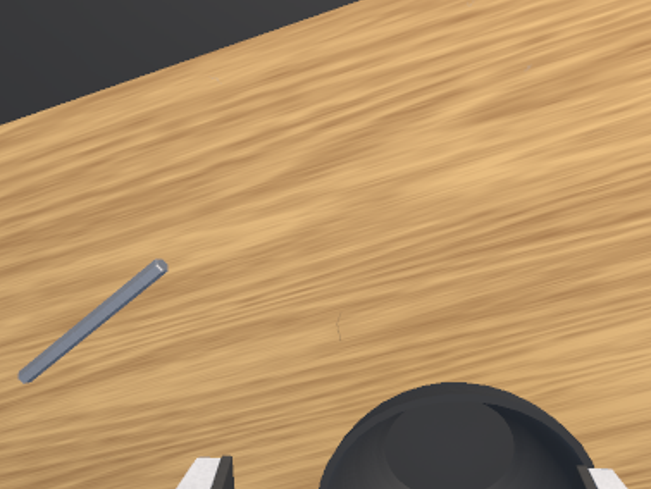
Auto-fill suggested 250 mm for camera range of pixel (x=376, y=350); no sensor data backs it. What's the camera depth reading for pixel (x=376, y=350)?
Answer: Approximately 223 mm.
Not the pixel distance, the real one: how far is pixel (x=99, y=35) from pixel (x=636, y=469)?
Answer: About 260 mm, straight-line.
